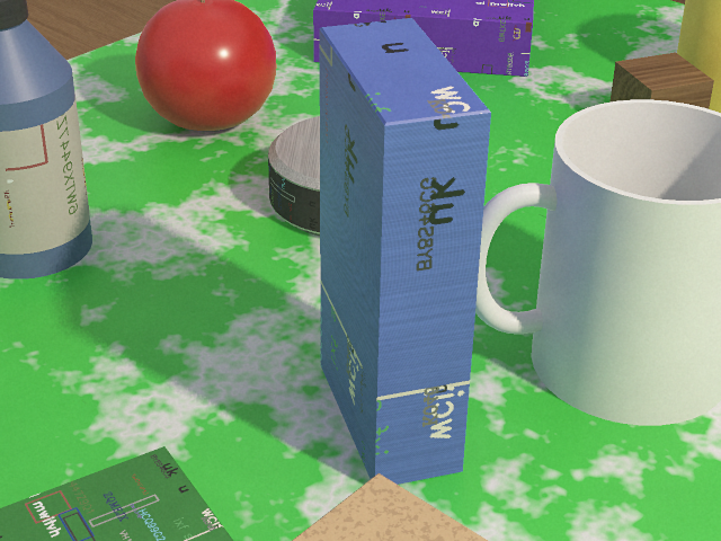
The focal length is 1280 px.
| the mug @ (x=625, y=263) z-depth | 513mm |
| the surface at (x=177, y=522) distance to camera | 474mm |
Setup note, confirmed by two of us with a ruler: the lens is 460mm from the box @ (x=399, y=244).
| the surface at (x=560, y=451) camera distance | 546mm |
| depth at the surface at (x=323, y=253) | 550mm |
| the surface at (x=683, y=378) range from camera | 548mm |
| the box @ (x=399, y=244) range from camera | 460mm |
